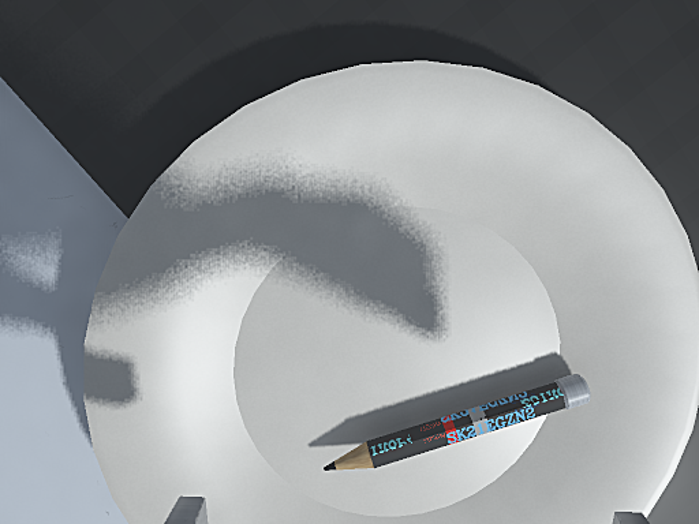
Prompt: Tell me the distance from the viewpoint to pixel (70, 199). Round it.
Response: 18 centimeters.

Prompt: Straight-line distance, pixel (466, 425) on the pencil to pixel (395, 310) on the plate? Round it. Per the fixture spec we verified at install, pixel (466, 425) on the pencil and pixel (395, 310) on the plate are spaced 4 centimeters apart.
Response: 4 centimeters.

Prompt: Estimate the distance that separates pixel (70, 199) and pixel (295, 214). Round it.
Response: 6 centimeters.

